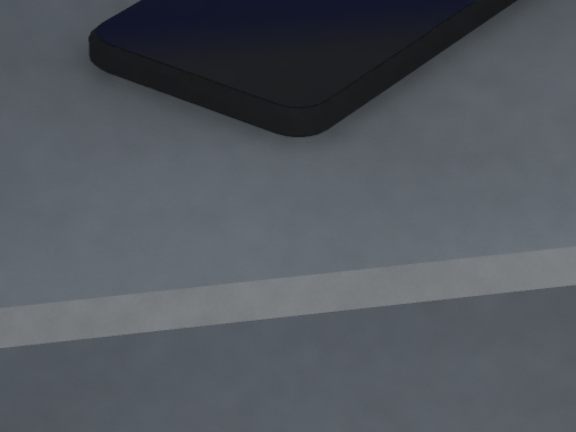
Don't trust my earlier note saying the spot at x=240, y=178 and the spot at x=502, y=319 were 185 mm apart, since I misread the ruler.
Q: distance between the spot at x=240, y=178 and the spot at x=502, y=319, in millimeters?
214 mm.
